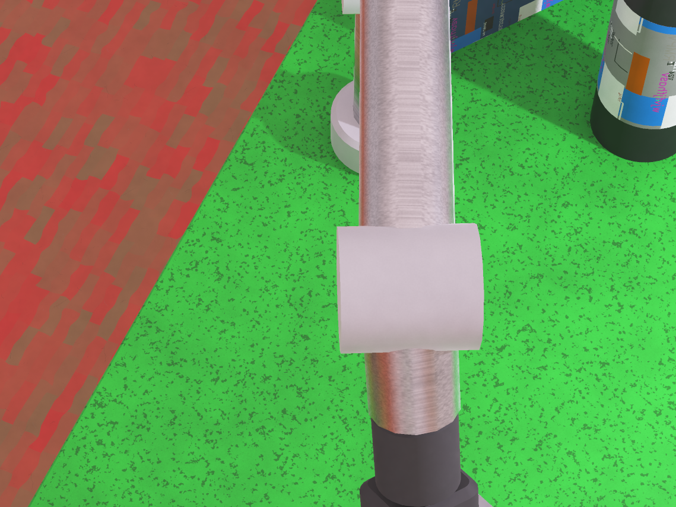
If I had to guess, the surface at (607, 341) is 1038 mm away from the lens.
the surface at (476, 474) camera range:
1122 mm
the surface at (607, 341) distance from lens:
1181 mm
